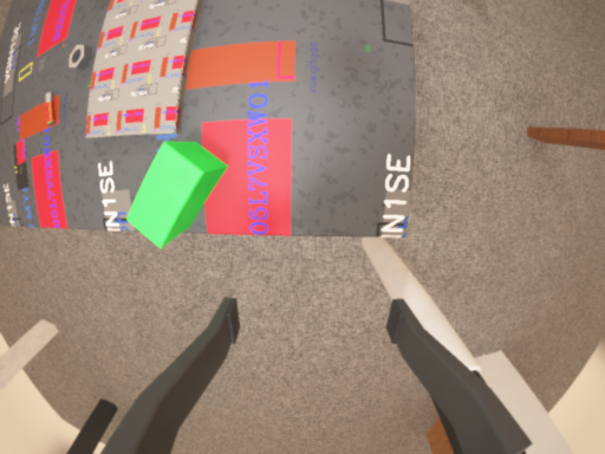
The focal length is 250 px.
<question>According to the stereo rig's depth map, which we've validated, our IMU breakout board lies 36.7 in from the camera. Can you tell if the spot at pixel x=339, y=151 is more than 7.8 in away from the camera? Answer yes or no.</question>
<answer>yes</answer>
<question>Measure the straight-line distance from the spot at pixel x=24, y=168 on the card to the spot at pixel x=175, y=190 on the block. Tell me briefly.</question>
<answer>Somewhere around 15.3 in.</answer>
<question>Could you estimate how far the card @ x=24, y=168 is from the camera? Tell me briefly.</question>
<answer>Around 9.3 in.</answer>
